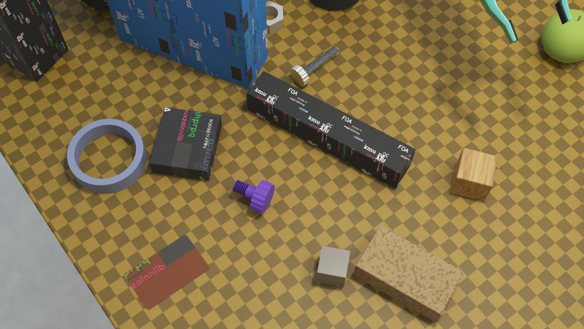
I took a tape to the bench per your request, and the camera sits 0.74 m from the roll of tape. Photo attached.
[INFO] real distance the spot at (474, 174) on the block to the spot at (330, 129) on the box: 0.142 m
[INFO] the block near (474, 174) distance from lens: 0.692 m
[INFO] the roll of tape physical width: 0.073 m
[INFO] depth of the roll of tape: 0.74 m
